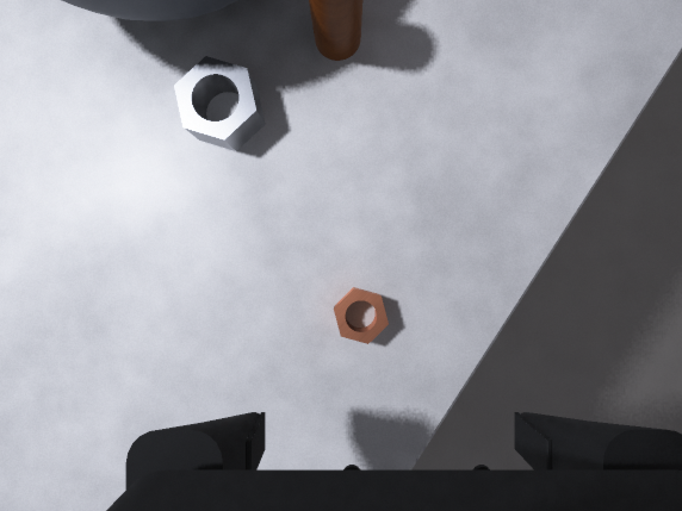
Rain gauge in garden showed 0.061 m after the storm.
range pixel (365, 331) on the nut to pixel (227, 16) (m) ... 0.192
